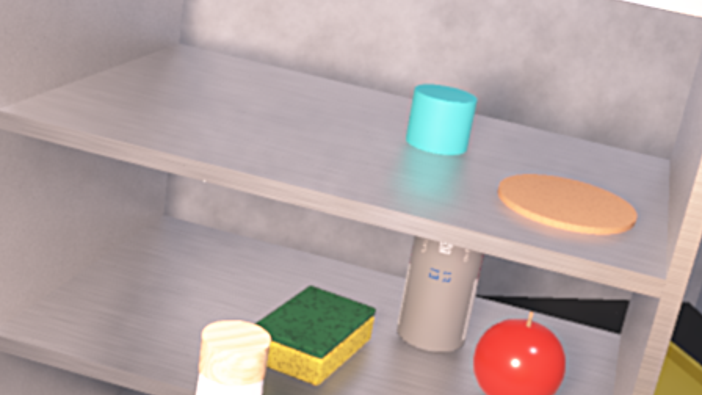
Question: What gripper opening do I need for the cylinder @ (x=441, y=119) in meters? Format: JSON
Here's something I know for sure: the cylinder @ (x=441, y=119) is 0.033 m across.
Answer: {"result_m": 0.033}

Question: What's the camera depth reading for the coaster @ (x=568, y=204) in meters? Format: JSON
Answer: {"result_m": 0.517}

